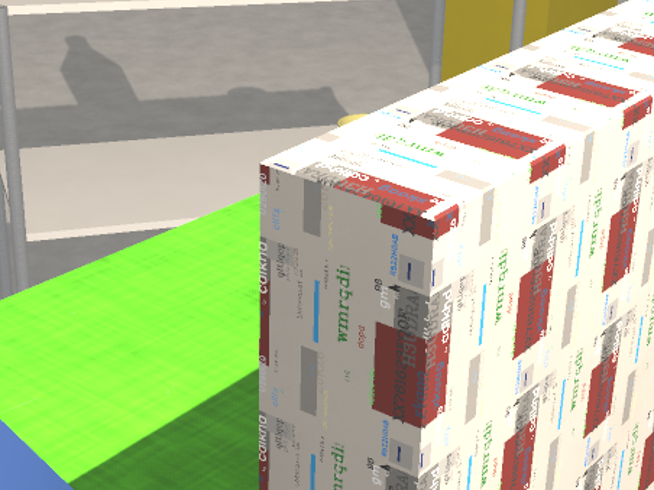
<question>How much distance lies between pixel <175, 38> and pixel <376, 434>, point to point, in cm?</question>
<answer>about 353.2 centimeters</answer>
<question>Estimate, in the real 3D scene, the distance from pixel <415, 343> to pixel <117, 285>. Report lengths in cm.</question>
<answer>about 39.2 centimeters</answer>
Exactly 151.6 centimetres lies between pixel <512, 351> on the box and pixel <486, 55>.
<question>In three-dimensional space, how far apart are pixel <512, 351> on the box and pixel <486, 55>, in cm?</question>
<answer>151.6 centimeters</answer>
